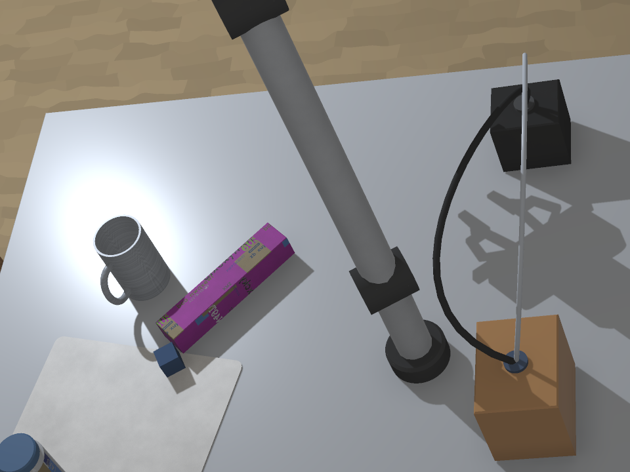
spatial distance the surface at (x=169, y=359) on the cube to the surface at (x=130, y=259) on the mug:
0.5 ft
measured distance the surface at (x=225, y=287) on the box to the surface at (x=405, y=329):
1 ft
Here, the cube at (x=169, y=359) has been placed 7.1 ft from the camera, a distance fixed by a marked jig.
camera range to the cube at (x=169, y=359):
7.1 ft
